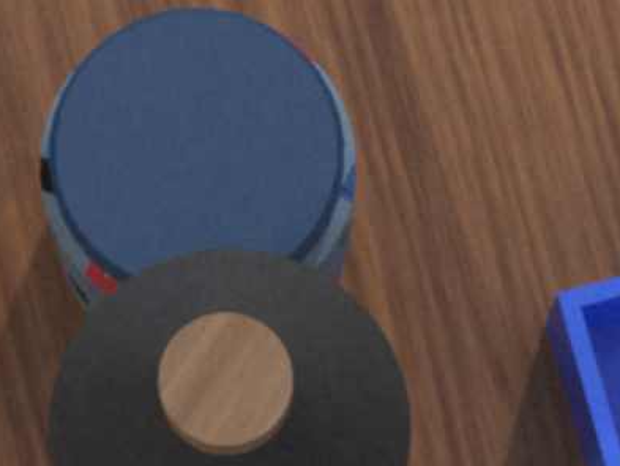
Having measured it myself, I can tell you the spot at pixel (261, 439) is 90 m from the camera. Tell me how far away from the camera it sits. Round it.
Roughly 90 cm. The 90 m figure must have the wrong number or unit.
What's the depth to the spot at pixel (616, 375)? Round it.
121 cm.
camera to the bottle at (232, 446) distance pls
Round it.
89 cm.
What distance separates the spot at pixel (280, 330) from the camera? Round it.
93 cm.
